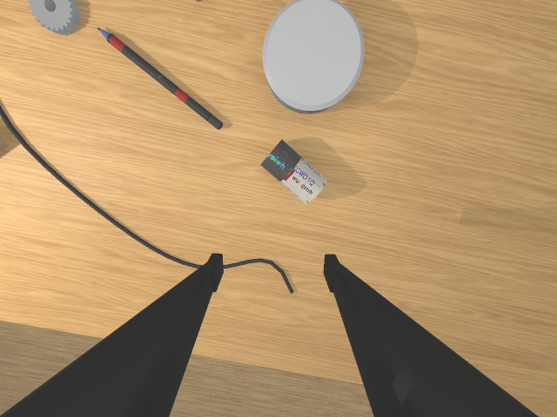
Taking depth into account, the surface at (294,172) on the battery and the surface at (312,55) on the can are 9.7 centimeters apart.
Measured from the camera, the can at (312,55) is 19.2 centimeters away.
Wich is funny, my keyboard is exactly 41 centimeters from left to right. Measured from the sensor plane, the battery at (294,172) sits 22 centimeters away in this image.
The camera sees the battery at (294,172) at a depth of 22 centimeters.
